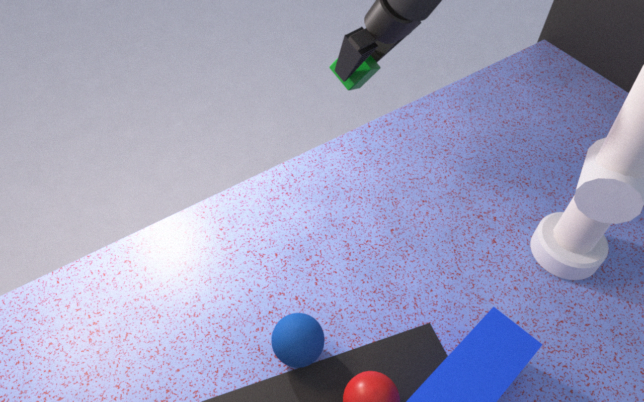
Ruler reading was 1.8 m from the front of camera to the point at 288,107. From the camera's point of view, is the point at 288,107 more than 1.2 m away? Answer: yes
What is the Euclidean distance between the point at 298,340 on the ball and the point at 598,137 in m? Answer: 0.593 m
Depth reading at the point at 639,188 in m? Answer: 0.55 m
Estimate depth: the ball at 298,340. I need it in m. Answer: 0.558 m
